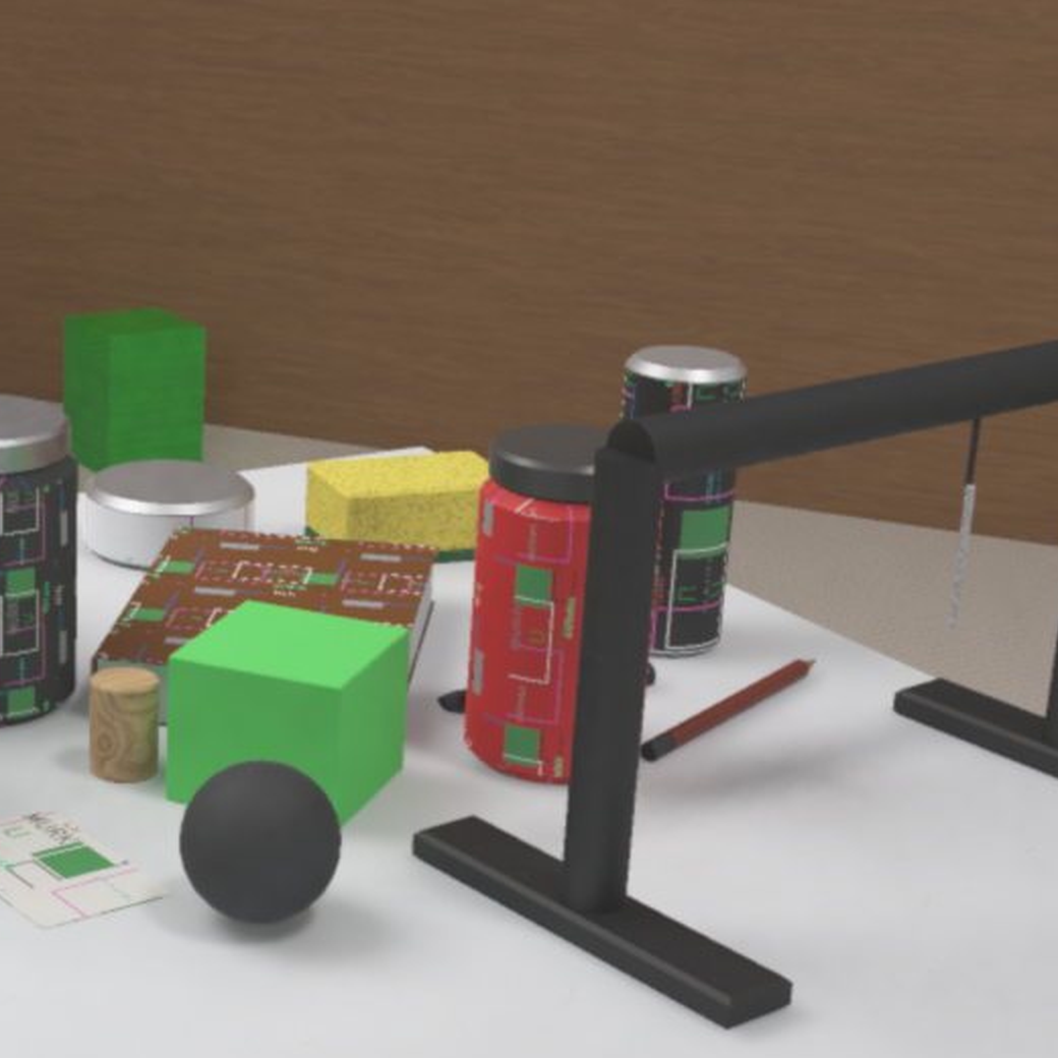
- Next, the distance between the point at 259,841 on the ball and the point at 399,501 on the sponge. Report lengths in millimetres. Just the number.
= 422
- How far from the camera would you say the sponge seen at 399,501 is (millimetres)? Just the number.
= 1265
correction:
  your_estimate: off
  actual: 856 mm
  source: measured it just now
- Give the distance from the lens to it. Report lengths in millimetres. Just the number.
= 856
